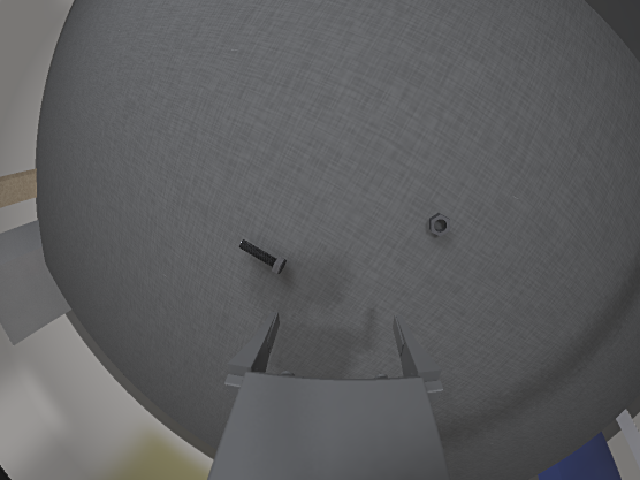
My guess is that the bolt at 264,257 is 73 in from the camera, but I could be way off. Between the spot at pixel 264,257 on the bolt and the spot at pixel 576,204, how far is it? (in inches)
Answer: 9.7
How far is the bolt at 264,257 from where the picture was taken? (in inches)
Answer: 7.4
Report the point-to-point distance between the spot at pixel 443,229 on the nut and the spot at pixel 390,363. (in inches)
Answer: 5
